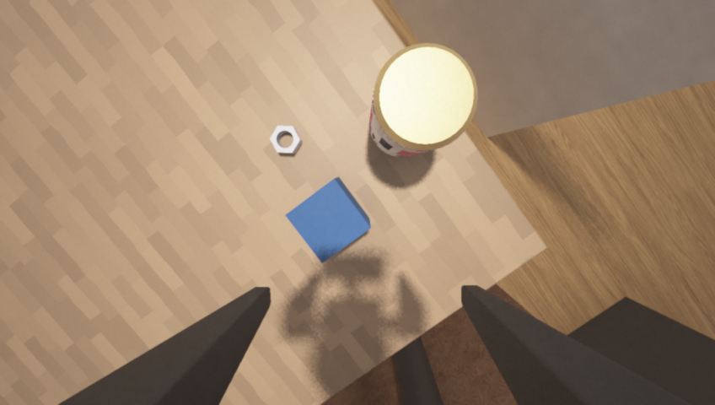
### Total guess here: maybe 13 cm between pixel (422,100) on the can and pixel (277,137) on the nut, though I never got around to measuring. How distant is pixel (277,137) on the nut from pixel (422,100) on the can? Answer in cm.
16.6 cm

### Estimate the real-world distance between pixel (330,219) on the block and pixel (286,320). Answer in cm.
14.3 cm

